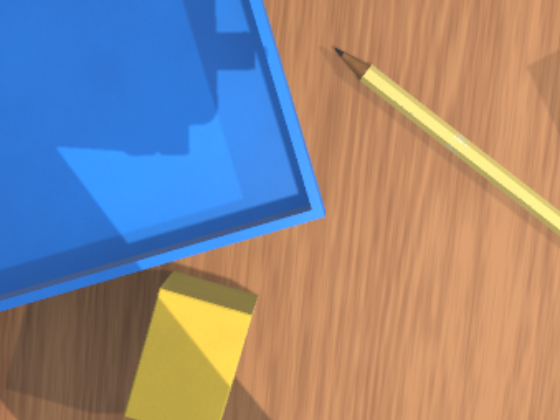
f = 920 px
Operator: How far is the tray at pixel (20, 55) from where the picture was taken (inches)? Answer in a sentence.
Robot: Seen from the camera, the tray at pixel (20, 55) lies at a depth of 13.5 inches.
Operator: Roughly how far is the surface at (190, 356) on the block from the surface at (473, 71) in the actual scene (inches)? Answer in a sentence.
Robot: Taking depth into account, the surface at (190, 356) on the block and the surface at (473, 71) are 5.8 inches apart.
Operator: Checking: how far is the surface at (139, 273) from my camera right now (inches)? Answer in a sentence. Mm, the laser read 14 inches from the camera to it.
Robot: Along the camera's viewing axis, the surface at (139, 273) is 14 inches out.
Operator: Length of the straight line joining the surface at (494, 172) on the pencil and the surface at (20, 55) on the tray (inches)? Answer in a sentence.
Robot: A string stretched from the surface at (494, 172) on the pencil to the surface at (20, 55) on the tray would measure 7.1 inches.
